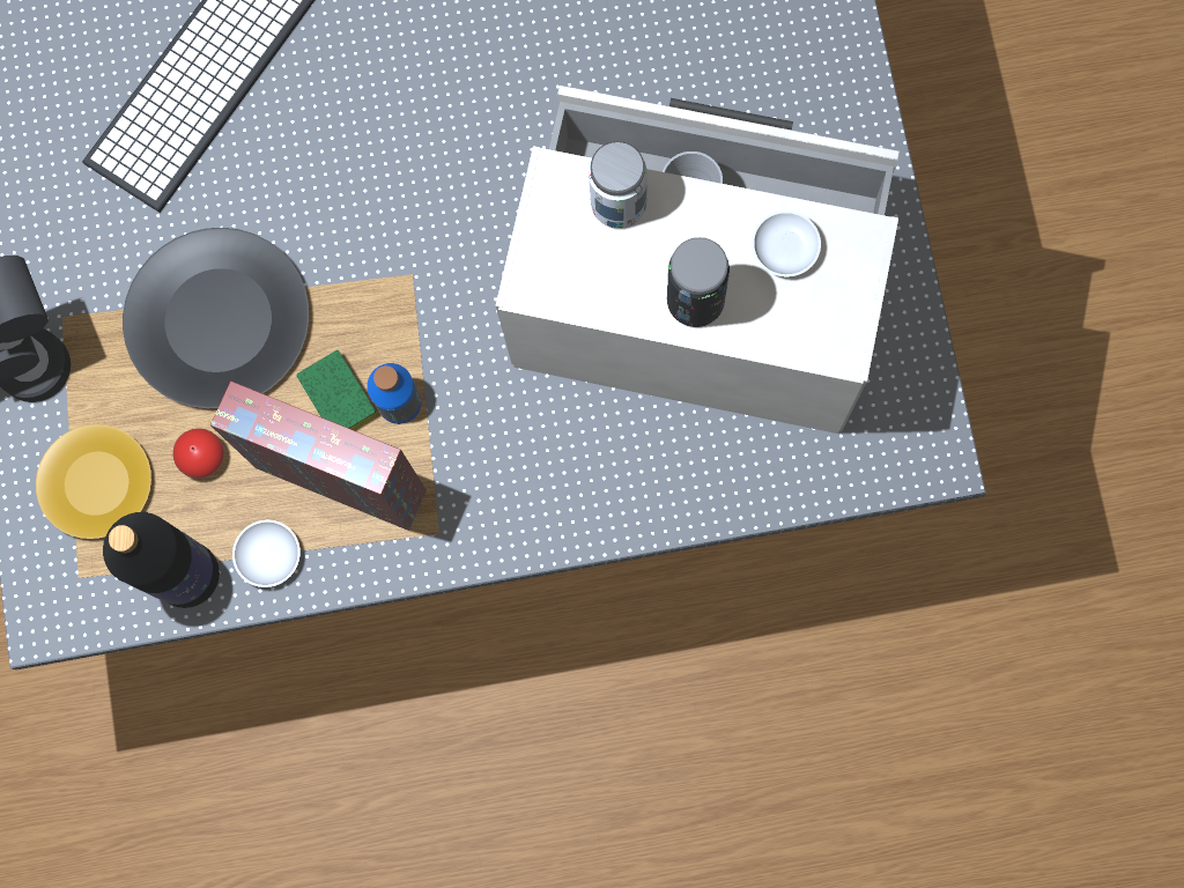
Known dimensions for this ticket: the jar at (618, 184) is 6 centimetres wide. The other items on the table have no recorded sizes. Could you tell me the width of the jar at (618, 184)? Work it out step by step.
Physical size = 6.0 cm (from the question)
Answer: 6.0 cm
